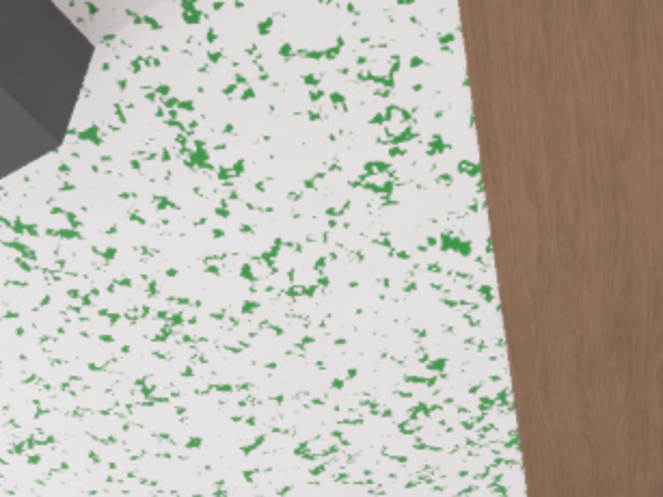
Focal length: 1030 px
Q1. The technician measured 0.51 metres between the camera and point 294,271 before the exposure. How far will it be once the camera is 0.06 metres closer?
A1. That comes to 0.45 metres.

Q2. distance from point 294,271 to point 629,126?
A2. I get 1.195 metres.

